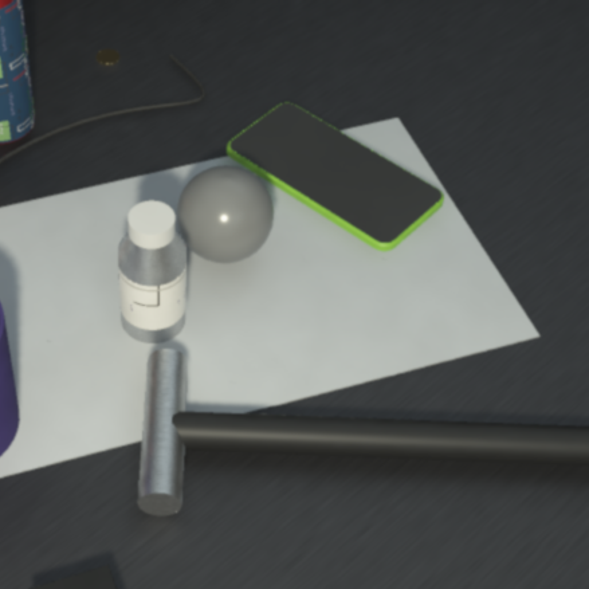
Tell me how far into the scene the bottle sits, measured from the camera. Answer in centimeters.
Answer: 81.5 centimetres
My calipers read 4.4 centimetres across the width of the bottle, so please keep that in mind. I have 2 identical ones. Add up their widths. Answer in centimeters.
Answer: 8.8 centimetres
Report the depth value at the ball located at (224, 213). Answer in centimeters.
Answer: 87.1 centimetres
